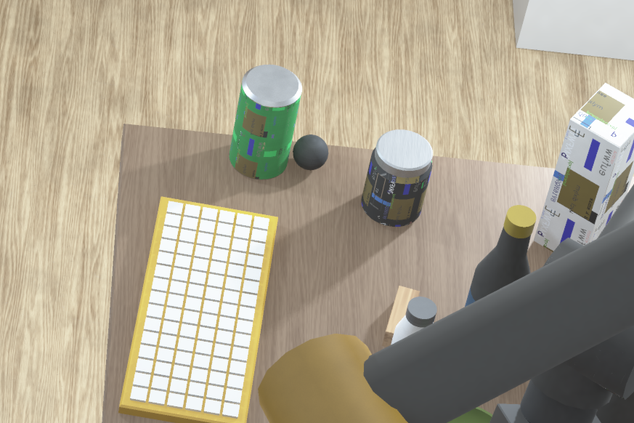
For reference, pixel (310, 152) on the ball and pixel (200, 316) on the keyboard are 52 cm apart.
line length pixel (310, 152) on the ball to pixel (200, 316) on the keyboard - 52 cm
